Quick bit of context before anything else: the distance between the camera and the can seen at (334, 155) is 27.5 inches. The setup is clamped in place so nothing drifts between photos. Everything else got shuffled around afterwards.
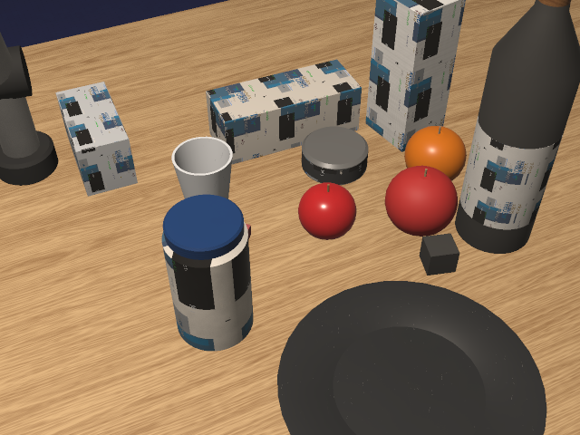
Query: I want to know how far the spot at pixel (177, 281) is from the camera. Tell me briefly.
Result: The range from the camera to the spot at pixel (177, 281) is 20.4 inches.
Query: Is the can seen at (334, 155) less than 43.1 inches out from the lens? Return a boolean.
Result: true
